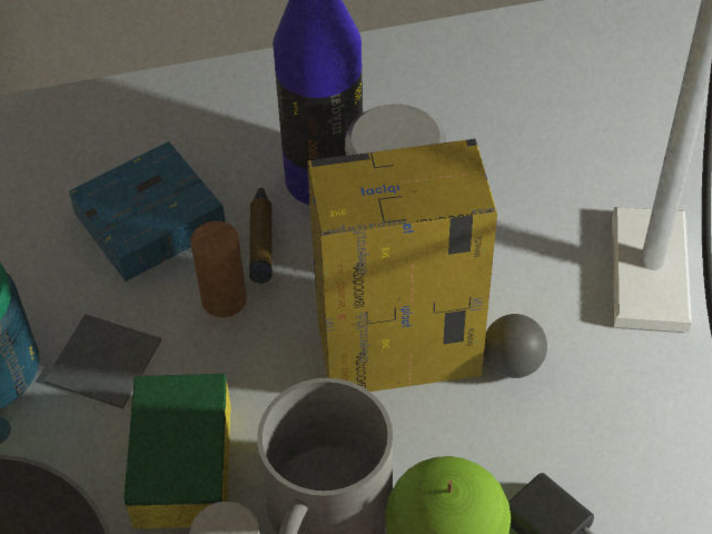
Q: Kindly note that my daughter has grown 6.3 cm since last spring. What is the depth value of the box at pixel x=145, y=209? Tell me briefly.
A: The box at pixel x=145, y=209 sits about 99.5 cm away.
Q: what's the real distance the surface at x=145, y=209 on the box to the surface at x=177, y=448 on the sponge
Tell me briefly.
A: They're about 20.7 cm apart.
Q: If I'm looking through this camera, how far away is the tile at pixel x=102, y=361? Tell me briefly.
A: It's 94.6 cm away.
